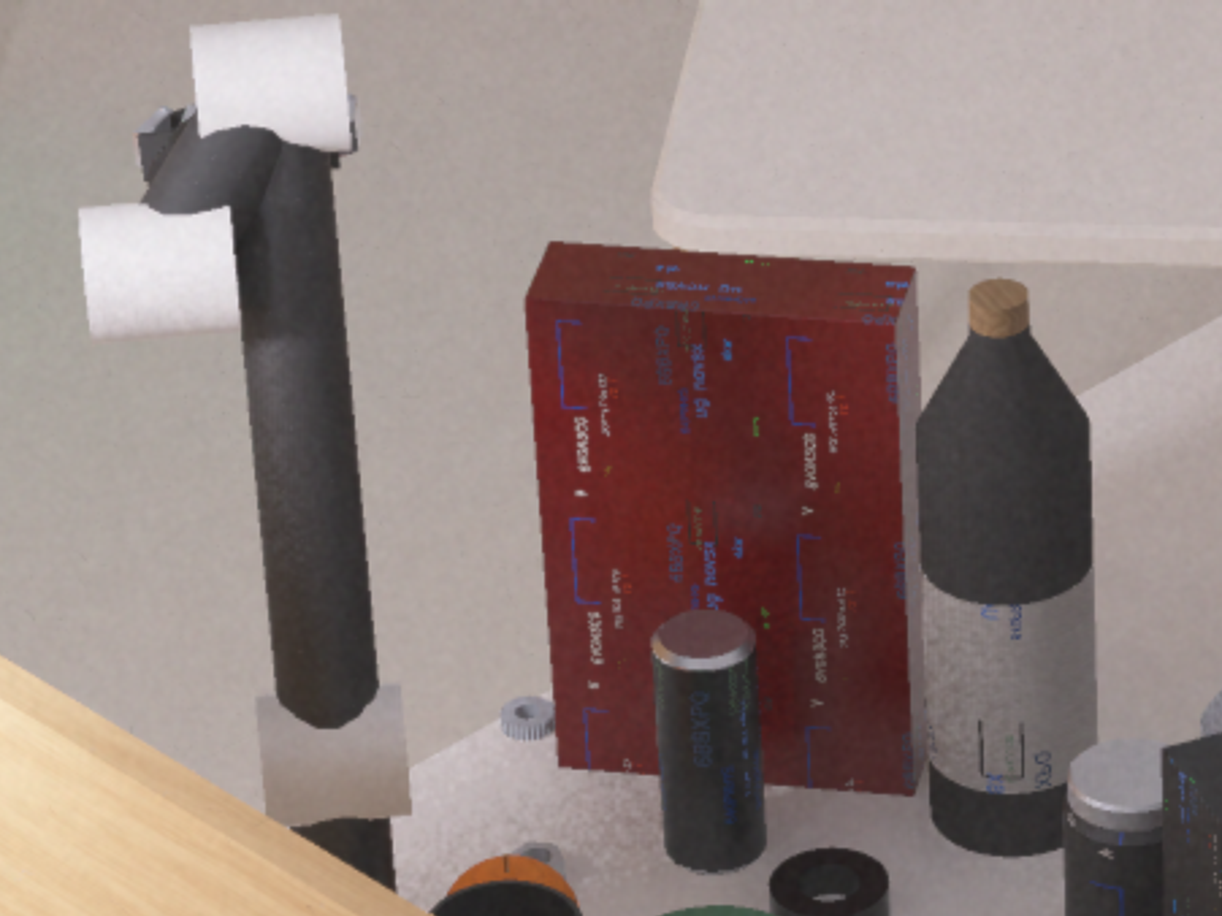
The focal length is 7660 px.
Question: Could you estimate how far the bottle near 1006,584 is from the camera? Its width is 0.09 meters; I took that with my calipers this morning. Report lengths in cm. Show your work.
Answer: True size ≈ 9.0 cm (from the question)
Endpoints: (922, 569), (1092, 565)
Size in pixels = √((1092 - 922)² + (569 - 565)²) = 170 px
Depth = focal length · true size / size in pixels = 7660 · 9.0 / 170 = 405.5 cm
